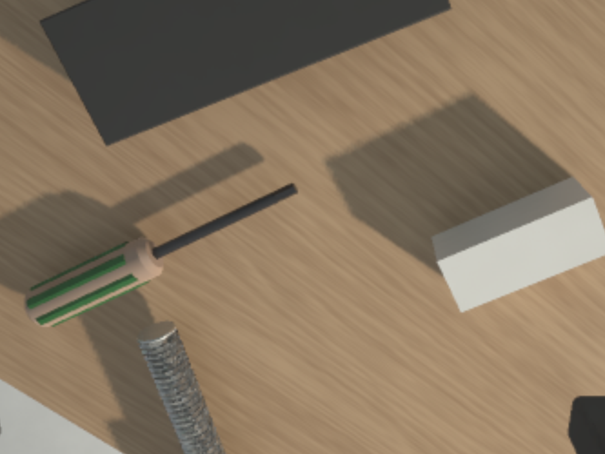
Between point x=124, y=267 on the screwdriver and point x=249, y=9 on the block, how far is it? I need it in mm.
Approx. 134 mm
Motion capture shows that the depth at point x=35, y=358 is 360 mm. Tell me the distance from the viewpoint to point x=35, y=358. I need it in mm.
360 mm
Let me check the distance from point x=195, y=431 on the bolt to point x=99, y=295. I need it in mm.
Approx. 84 mm
